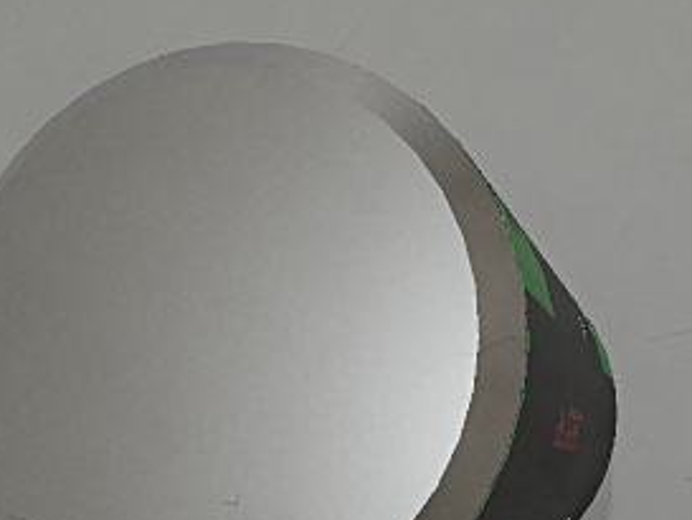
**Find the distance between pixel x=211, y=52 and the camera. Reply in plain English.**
Along the camera's viewing axis, pixel x=211, y=52 is 13.1 cm out.

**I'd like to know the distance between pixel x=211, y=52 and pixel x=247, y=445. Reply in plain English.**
From pixel x=211, y=52 to pixel x=247, y=445 it is 4.3 cm.

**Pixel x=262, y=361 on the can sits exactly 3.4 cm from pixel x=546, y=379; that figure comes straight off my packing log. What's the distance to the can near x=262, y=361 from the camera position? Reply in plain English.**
The camera sees the can near x=262, y=361 at a depth of 12.5 cm.

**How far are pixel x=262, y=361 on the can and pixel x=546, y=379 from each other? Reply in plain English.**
Measured point to point, pixel x=262, y=361 on the can and pixel x=546, y=379 are 3.4 cm apart.

